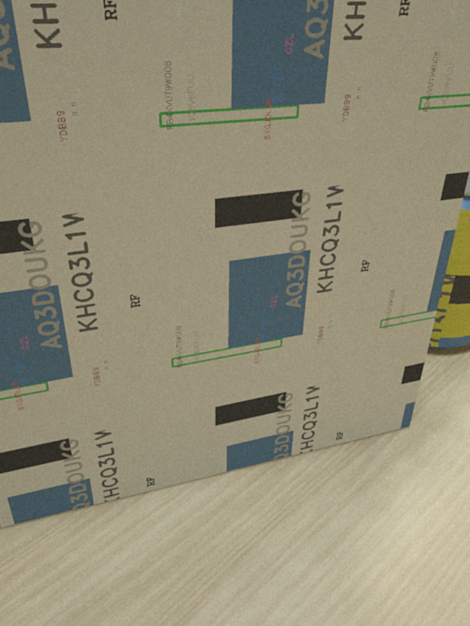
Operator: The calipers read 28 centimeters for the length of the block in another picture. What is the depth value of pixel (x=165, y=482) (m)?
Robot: Approx. 0.24 m
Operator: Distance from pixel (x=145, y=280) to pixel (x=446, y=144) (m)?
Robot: Approx. 0.109 m
